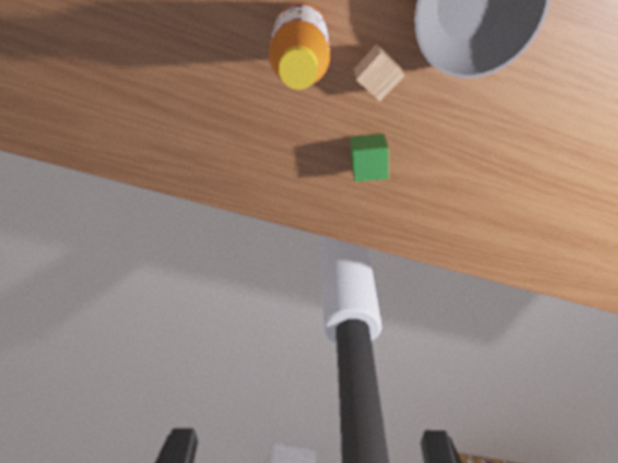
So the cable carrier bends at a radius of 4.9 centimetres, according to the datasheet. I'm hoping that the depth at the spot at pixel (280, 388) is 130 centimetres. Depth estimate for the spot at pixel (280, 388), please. Maybe 235 centimetres.
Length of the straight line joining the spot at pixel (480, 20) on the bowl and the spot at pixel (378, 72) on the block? They're about 11.3 centimetres apart.
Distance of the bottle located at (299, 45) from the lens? Looks like 35.5 centimetres.
